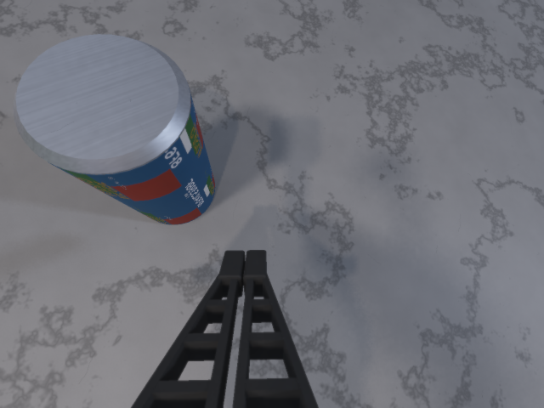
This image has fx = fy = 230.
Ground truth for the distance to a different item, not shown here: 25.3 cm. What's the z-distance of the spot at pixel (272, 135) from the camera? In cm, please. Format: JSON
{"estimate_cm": 23.6}

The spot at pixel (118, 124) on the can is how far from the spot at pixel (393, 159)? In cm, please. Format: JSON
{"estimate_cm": 24.8}

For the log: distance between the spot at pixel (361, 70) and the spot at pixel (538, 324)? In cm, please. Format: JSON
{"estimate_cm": 31.6}

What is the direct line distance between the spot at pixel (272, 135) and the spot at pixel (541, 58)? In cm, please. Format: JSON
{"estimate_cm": 41.1}

